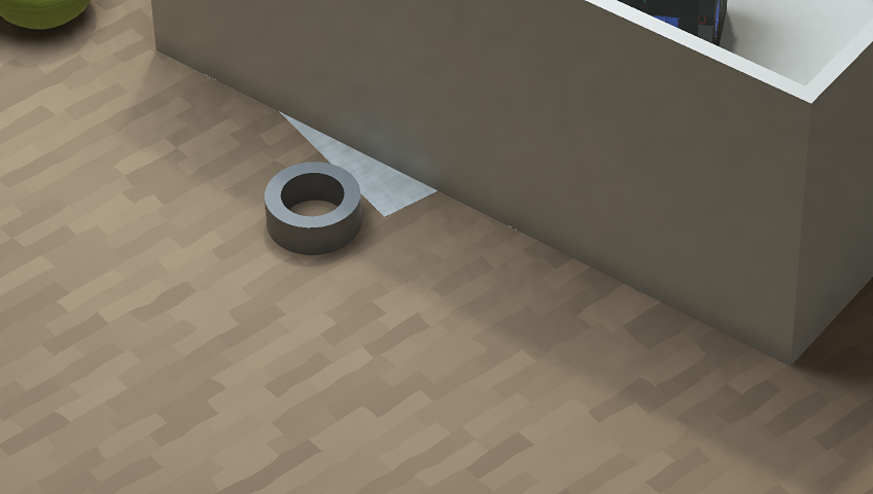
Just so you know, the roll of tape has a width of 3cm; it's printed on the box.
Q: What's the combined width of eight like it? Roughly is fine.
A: Going by the figure you gave, it's 24cm.
